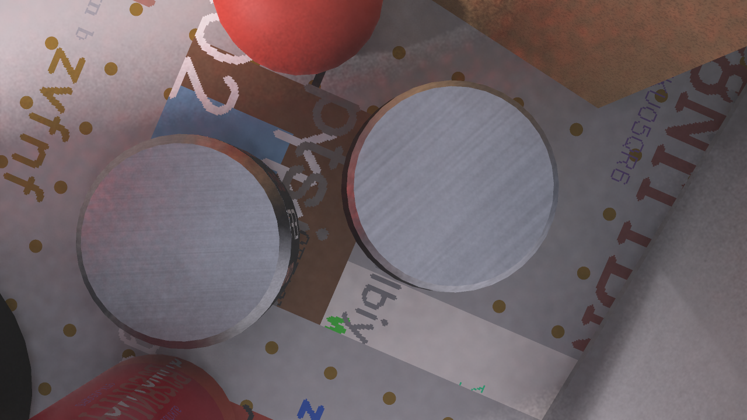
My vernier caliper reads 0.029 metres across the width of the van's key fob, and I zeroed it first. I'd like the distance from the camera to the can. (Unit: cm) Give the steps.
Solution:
Actual size ≈ 8.5 cm
Opposite edges: (84, 200), (287, 284)
Apparent size = √((287 - 84)² + (284 - 200)²) = 220 px
Focal length ≈ 580 px
Distance from the camera = focal length · actual size / apparent size = 580 · 8.5 / 220 = 22.4 cm
